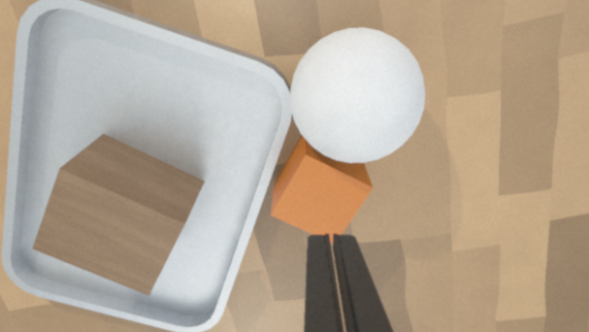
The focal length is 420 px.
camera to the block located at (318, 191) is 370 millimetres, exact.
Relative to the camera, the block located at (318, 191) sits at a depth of 370 millimetres.
